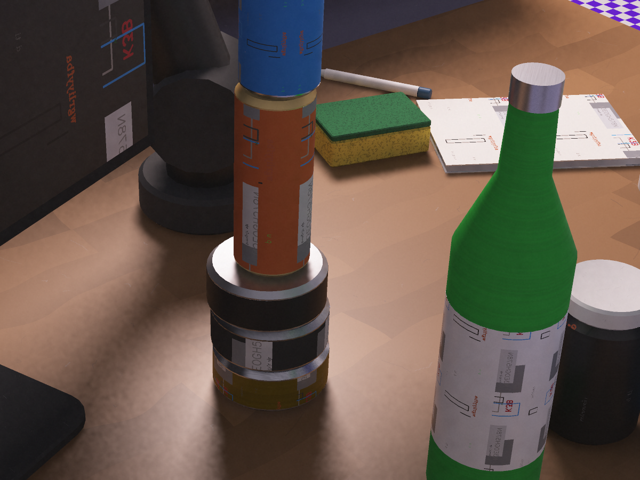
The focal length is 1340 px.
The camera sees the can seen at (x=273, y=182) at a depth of 87 centimeters.
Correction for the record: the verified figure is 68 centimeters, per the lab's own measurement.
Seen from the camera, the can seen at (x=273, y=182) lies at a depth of 68 centimeters.
